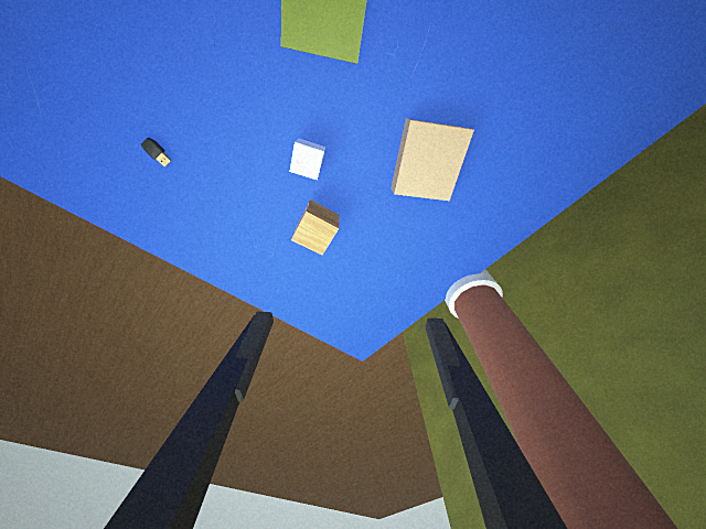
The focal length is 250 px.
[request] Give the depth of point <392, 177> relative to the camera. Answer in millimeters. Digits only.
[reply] 332
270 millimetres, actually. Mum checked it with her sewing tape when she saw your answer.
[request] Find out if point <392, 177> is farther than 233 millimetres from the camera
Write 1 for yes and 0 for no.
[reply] 1
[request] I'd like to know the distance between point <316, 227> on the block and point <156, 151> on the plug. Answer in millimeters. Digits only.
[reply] 169
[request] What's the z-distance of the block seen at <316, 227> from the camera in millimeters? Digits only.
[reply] 259
